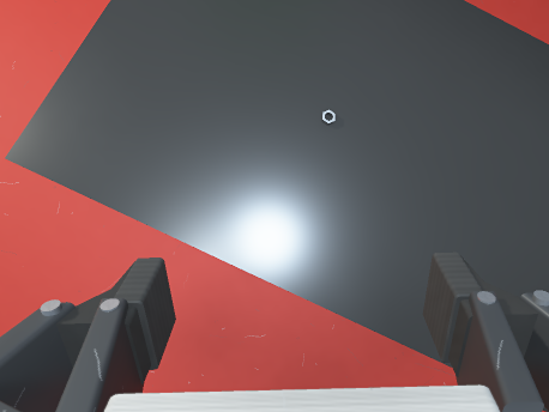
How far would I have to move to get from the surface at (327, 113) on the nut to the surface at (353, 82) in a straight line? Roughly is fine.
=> They're about 4 centimeters apart.
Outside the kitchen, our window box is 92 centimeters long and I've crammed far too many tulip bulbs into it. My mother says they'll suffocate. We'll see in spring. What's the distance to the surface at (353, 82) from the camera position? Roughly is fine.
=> Somewhere near 32 centimeters.
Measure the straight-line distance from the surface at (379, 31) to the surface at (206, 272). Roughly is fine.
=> It's about 24 centimeters.
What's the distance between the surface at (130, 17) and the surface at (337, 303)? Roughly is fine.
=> Just about 26 centimeters.
